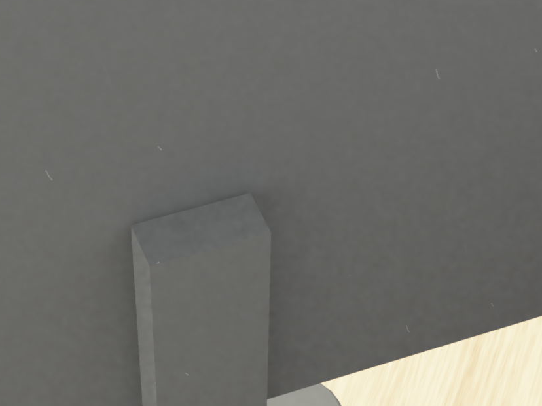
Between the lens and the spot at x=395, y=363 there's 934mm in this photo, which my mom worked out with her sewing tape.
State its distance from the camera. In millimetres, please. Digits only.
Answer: 934
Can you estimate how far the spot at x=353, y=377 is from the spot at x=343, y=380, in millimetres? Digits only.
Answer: 6
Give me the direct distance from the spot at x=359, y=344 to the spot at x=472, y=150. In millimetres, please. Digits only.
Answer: 116
